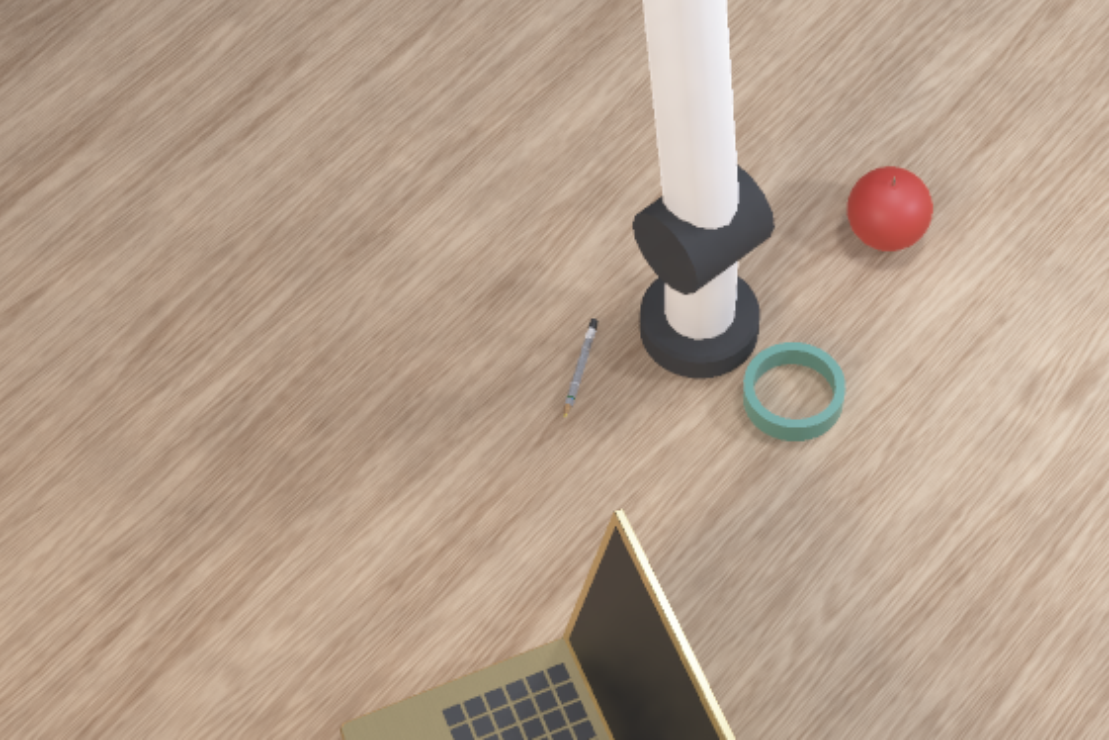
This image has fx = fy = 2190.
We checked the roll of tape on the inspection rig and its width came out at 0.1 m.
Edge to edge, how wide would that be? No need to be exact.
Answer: 0.1 m
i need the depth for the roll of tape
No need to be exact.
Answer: 2.2 m
